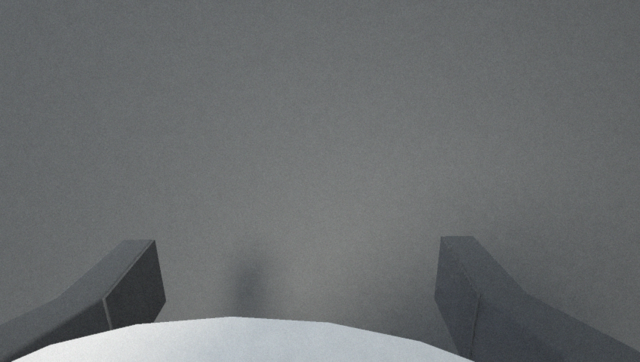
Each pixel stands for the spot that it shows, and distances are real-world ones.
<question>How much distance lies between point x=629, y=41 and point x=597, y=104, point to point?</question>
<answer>3.3 cm</answer>
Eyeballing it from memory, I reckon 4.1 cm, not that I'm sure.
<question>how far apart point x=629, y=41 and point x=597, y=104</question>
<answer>3.3 cm</answer>
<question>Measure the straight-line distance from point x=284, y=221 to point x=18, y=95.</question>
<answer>21.3 cm</answer>
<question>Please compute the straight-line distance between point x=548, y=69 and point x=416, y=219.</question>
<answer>8.8 cm</answer>
